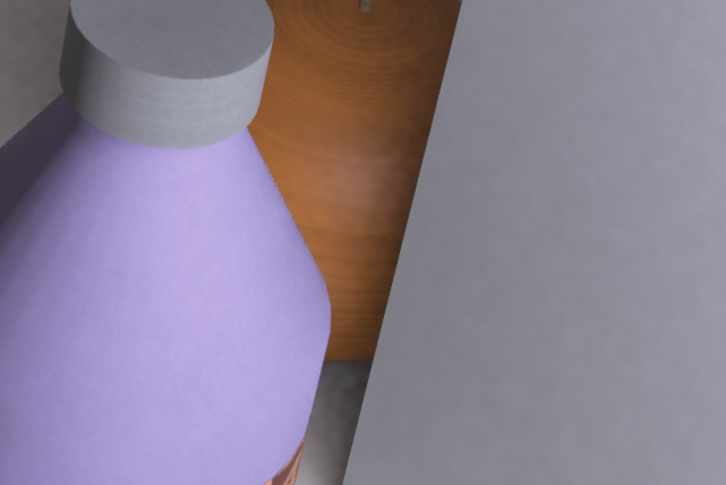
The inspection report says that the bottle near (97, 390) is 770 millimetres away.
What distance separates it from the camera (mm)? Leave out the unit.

770

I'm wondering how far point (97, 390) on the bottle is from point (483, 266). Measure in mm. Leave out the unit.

173

